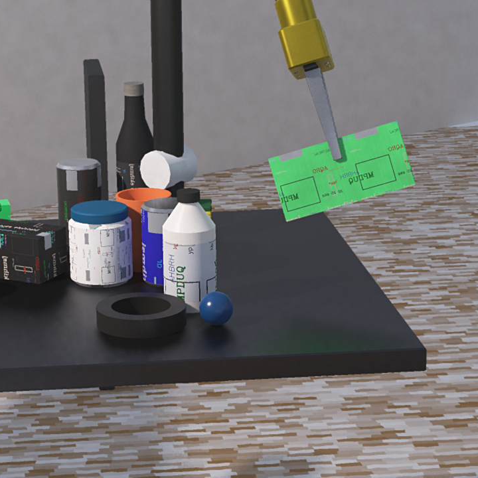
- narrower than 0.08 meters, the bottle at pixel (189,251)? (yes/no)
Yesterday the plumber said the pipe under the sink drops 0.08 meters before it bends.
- yes
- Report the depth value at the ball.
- 2.05 meters
